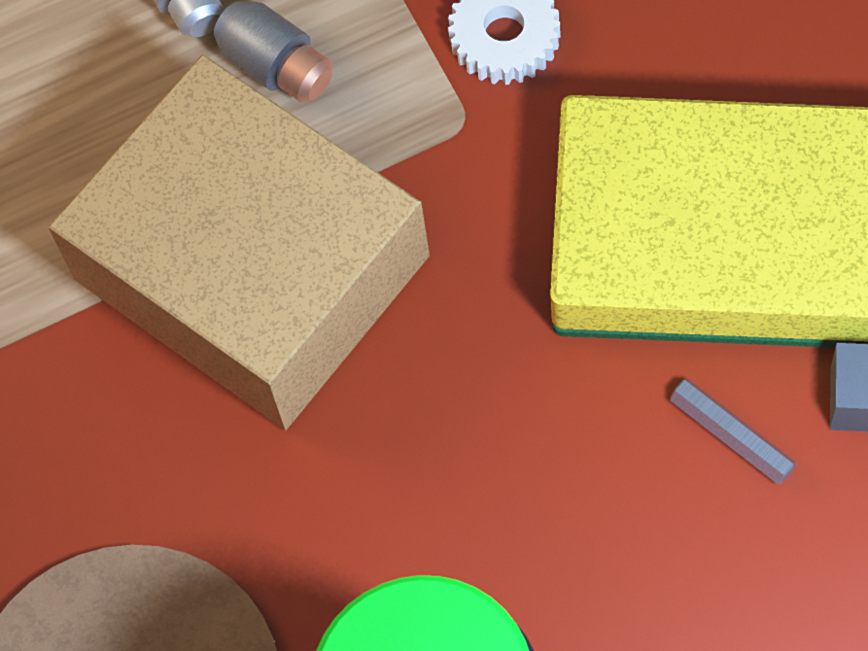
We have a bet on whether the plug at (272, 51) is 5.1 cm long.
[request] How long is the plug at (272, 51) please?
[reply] Approx. 4.3 cm.
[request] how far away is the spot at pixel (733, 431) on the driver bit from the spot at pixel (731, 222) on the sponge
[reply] Approx. 6.7 cm.
